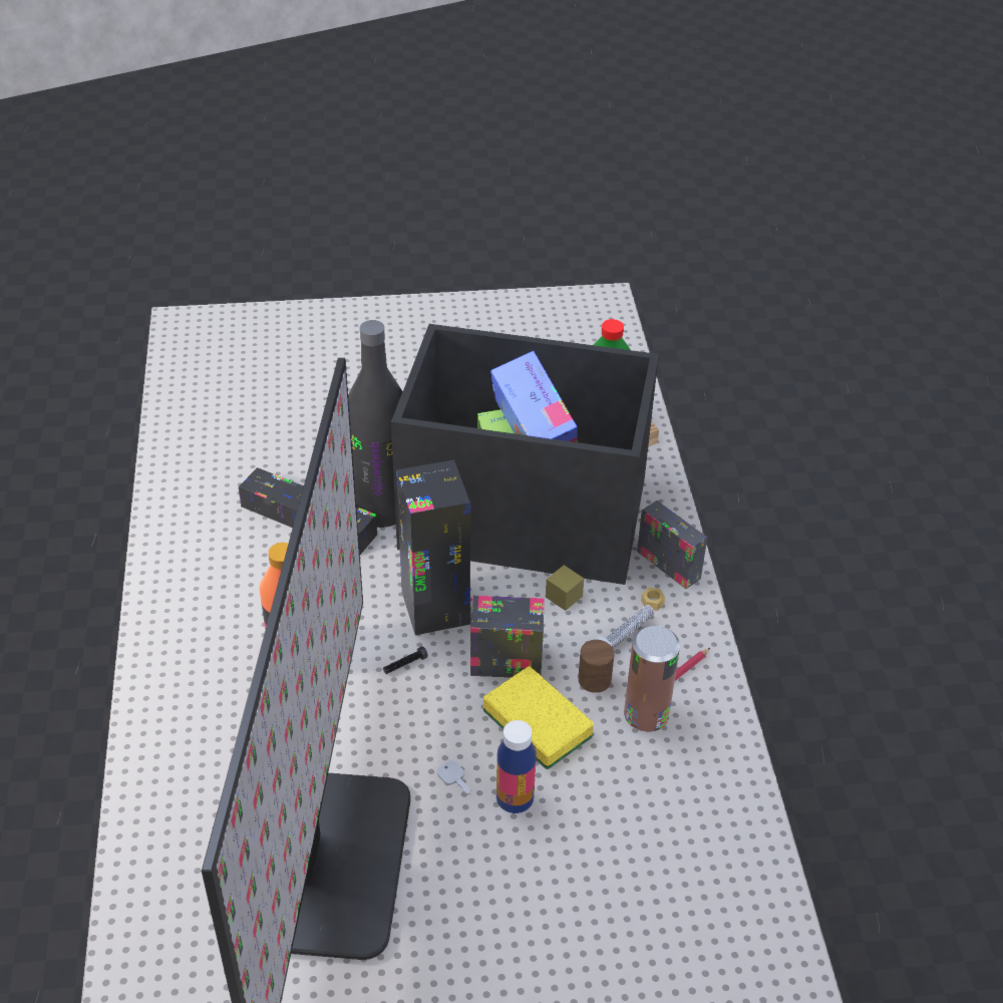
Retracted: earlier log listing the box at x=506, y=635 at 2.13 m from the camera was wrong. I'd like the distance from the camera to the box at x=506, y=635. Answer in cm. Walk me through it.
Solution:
Actual size ~ 8.4 cm
Edges: (470, 635), (542, 638)
Apparent size = sqrt((542 - 470)**2 + (638 - 635)**2) = 72 px
Focal length ~ 1460 px
Distance = focal length * actual size / apparent size = 1460 * 8.4 / 72 = 170.3 cm
